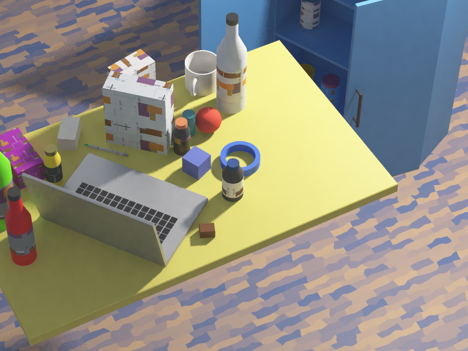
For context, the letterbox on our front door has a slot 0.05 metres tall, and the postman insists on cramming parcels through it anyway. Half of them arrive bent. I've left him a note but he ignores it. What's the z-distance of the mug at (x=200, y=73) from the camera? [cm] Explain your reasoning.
Actual span ≈ 11.9 cm
Edge pixels: (200, 50), (200, 95)
Apparent span = 95 − 50 = 45 px
Focal length ≈ 1360 px
Distance from the camera = focal length × actual span / apparent span = 1360 × 11.9 / 45 = 359.6 cm
